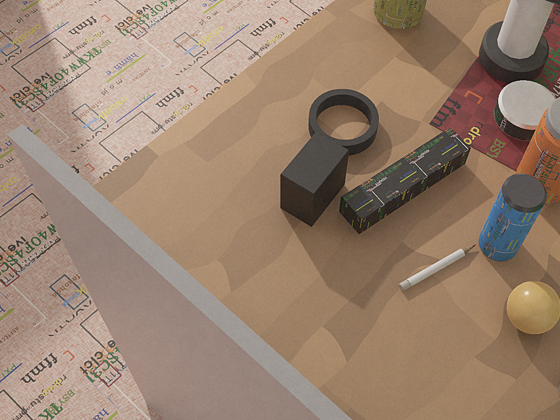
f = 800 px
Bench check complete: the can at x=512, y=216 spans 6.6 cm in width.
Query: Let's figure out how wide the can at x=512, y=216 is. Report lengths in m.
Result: 0.066
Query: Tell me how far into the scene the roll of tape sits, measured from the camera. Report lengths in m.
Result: 1.457
